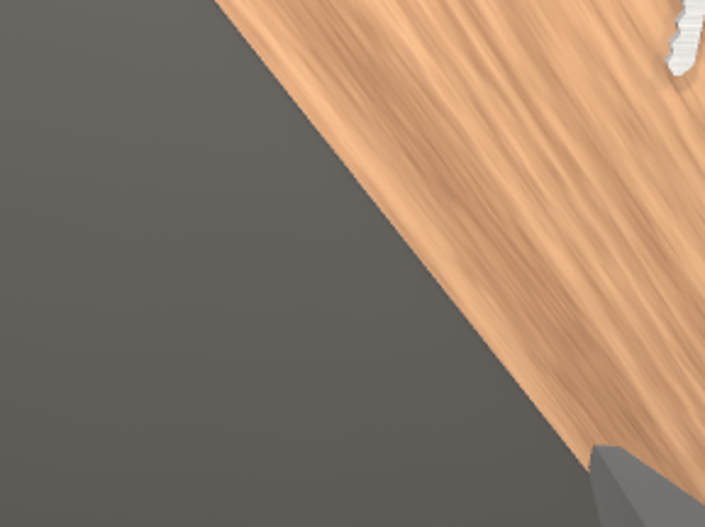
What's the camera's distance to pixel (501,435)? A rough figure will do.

It's roughly 33 centimeters from the lens.

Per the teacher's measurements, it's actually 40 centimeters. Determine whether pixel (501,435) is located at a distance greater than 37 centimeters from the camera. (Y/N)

Y

